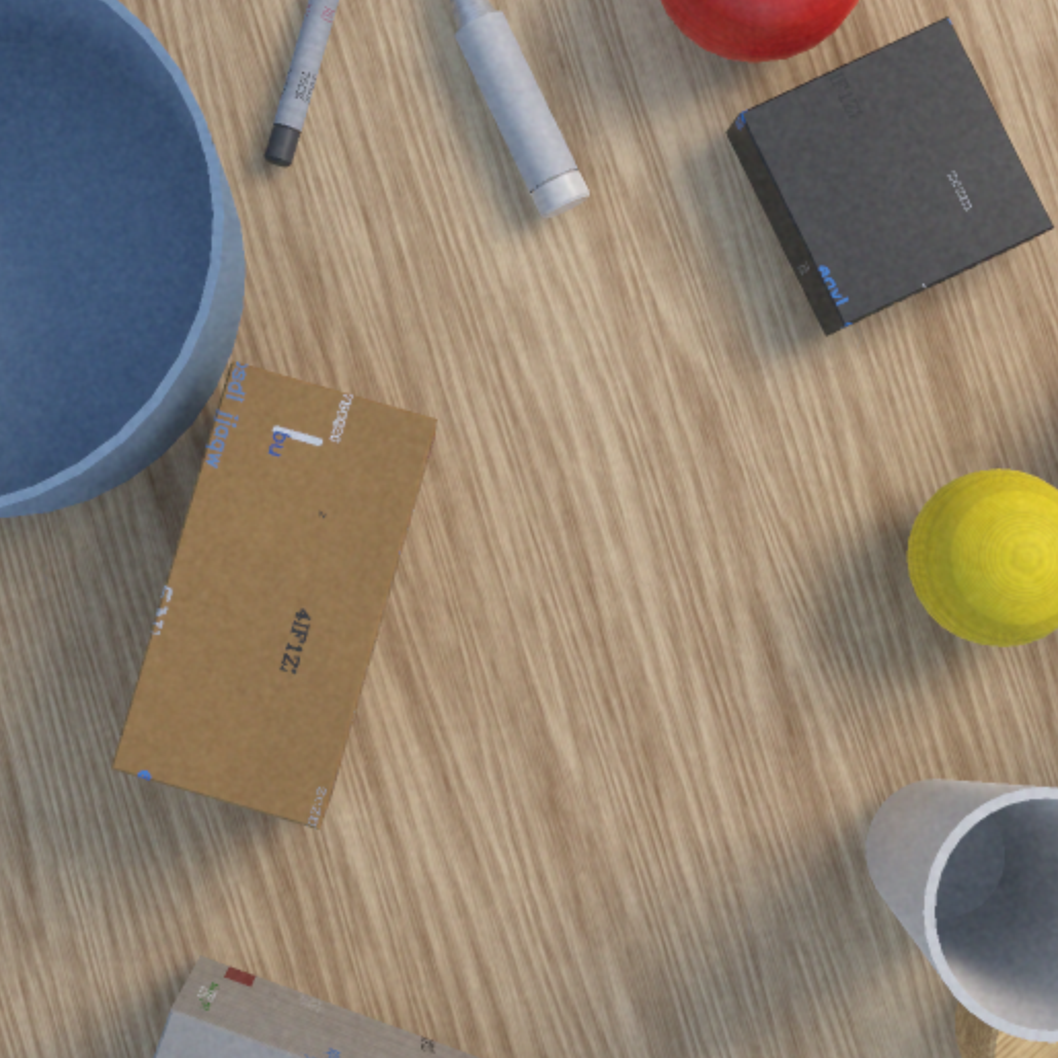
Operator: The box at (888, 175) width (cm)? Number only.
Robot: 8
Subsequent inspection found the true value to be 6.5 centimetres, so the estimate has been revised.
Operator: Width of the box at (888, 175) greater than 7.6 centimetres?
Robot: no
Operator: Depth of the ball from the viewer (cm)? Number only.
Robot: 46
